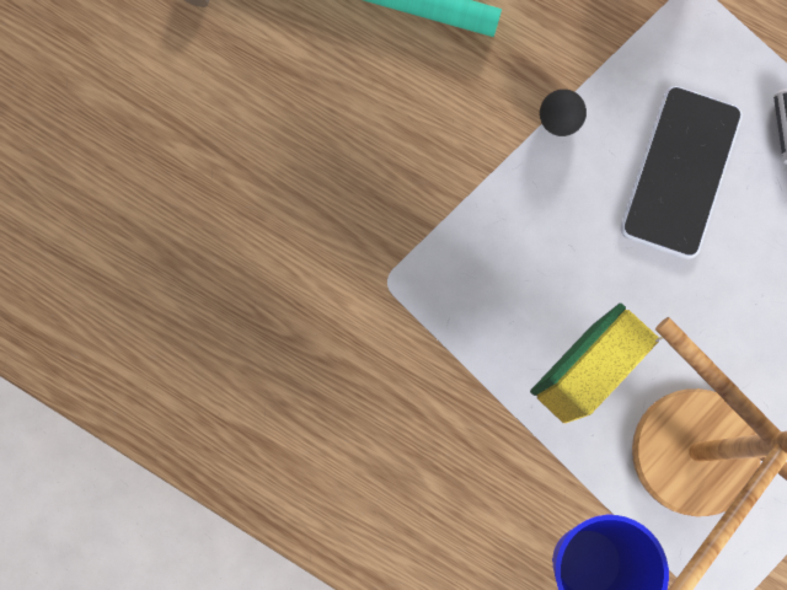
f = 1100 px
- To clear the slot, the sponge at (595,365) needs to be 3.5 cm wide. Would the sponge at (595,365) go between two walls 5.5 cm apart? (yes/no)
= Yes
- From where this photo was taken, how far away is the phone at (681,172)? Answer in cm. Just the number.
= 93.4
